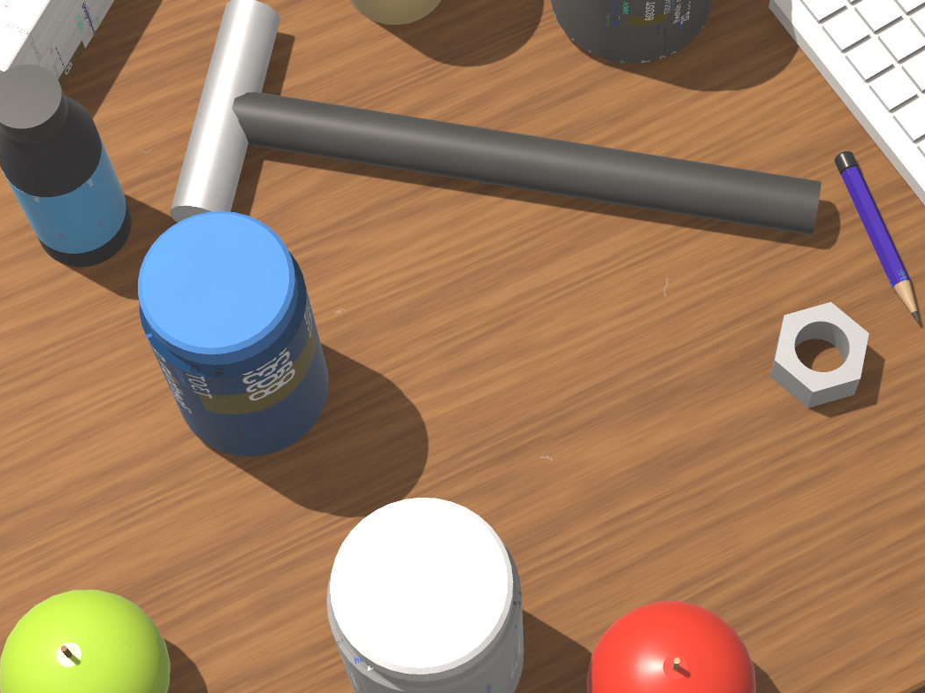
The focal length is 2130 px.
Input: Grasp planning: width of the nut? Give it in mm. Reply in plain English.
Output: Roughly 39 mm.
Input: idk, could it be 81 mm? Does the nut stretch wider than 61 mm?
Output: no
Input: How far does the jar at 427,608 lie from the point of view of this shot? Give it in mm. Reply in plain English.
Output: Around 798 mm.
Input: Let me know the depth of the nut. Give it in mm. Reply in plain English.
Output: 954 mm from the camera.
